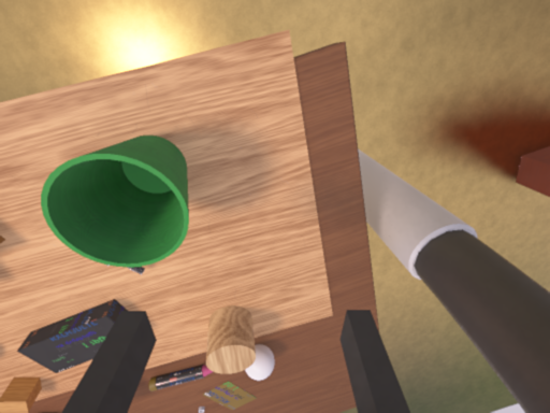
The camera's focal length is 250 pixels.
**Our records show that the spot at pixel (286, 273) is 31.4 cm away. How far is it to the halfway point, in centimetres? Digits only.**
15.7

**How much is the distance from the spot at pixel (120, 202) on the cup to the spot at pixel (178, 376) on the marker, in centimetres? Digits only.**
29.8

